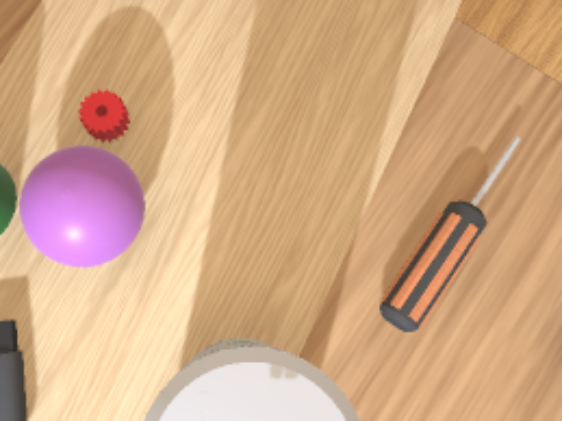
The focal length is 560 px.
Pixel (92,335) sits 27 centimeters from the camera.
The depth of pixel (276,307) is 28.2 centimeters.
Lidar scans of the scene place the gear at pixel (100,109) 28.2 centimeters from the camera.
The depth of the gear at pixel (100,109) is 28.2 centimeters.
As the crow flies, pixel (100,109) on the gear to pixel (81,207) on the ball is 7.6 centimeters.
